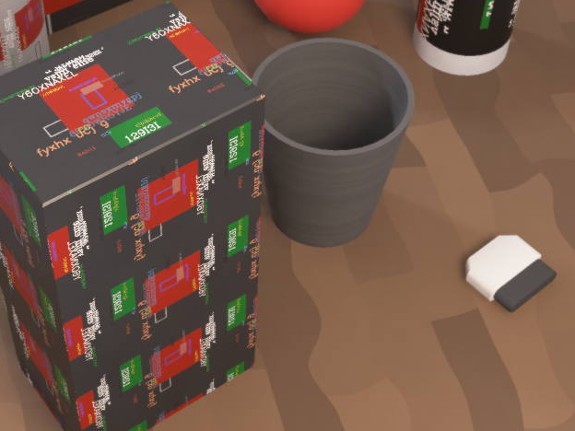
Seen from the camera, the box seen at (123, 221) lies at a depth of 42 centimetres.
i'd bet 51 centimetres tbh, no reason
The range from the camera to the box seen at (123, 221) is 42 centimetres.
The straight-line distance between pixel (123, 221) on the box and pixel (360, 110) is 21 centimetres.
